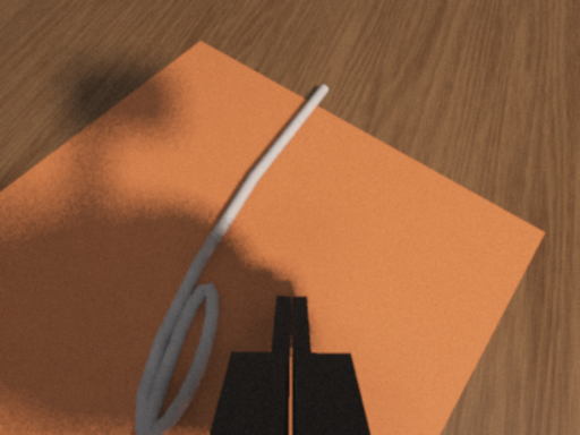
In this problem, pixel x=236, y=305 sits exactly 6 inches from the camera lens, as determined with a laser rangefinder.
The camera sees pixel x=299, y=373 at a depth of 4 inches.
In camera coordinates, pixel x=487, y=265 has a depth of 6 inches.
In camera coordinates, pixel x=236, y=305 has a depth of 6 inches.
